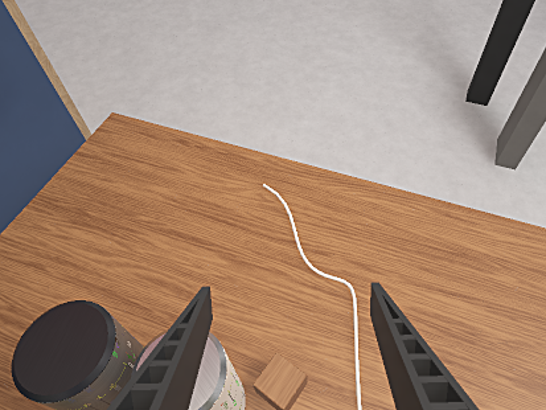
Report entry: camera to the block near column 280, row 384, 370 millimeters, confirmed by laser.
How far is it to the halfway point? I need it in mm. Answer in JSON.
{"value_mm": 185}
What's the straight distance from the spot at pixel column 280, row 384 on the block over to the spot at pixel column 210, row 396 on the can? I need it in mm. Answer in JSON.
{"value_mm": 101}
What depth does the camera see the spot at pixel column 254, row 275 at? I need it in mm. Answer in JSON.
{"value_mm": 467}
